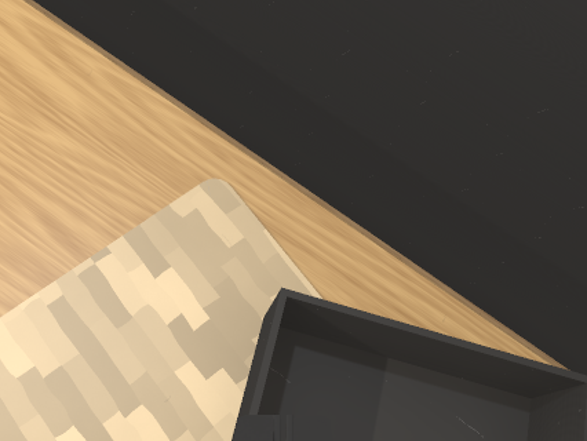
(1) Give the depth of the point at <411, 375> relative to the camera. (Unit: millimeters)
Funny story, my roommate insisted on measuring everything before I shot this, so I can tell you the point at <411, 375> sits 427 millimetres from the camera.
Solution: 427 millimetres
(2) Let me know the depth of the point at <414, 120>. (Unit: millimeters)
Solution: 878 millimetres
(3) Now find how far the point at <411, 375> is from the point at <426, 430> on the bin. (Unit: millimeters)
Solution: 30 millimetres
